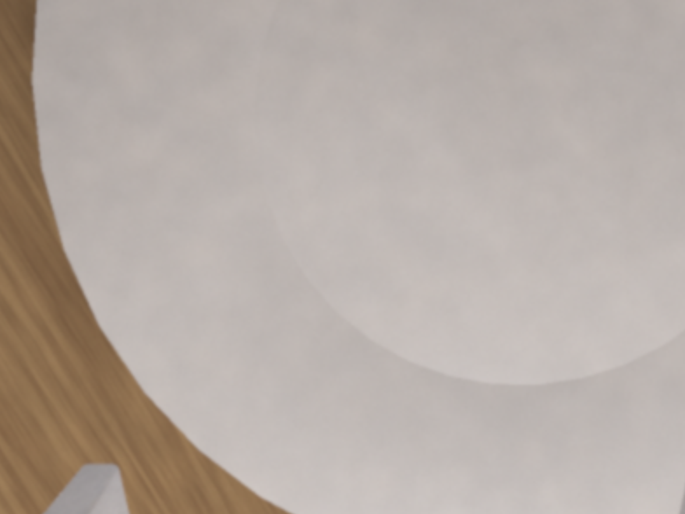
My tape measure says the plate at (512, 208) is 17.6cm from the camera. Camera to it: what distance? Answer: The camera is 17.6cm from the plate at (512, 208).
